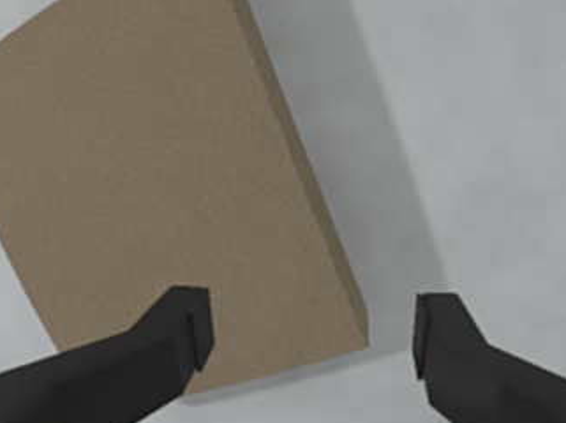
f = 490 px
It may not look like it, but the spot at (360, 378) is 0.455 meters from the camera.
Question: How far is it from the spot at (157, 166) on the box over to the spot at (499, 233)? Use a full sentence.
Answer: In the real scene, the spot at (157, 166) on the box and the spot at (499, 233) are separated by 0.289 meters, point to point.

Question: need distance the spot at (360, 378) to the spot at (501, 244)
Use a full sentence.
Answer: The Euclidean distance from the spot at (360, 378) to the spot at (501, 244) measures 0.189 meters.

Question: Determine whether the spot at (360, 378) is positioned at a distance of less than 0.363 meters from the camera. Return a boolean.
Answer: false

